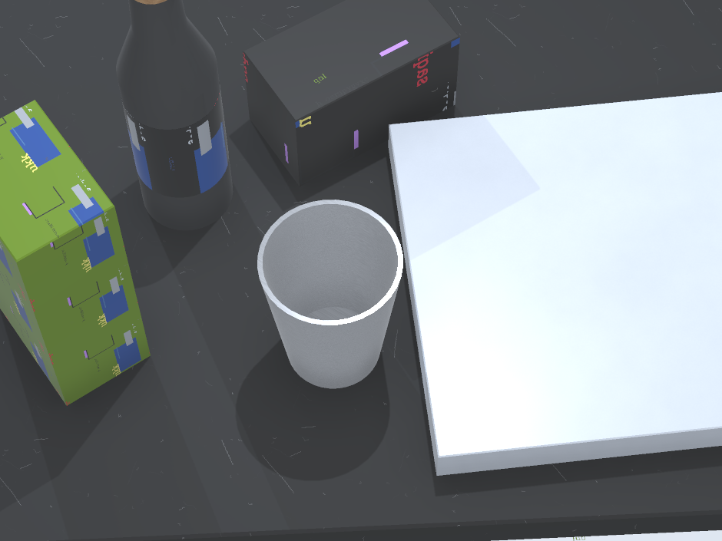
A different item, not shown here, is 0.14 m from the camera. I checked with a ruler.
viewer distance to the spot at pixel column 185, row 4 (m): 1.225
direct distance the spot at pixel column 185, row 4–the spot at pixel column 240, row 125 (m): 0.113
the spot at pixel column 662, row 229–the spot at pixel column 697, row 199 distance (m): 0.034
